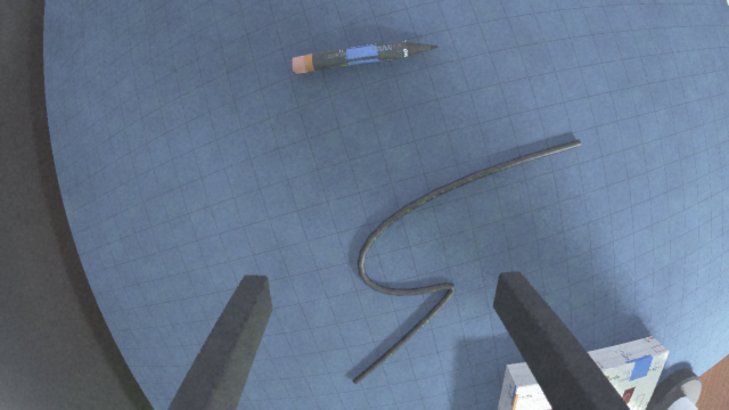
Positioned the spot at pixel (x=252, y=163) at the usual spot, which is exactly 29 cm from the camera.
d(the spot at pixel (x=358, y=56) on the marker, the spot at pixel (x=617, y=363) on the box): 39.5 cm
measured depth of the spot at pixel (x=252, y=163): 29 cm
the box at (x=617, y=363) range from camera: 25.2 cm
